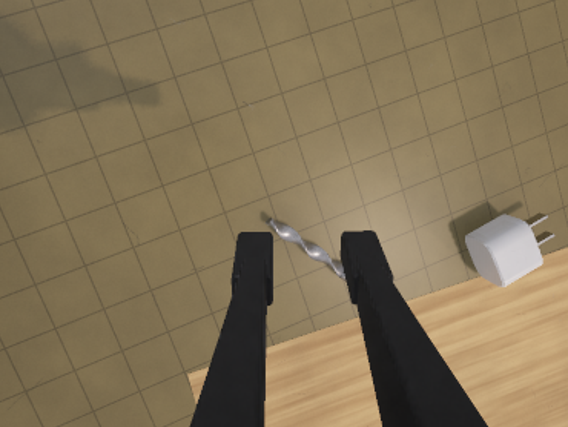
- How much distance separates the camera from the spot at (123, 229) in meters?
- about 0.232 meters
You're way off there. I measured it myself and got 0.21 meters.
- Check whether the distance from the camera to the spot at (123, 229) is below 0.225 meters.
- yep
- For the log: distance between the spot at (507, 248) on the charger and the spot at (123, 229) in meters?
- about 0.189 meters
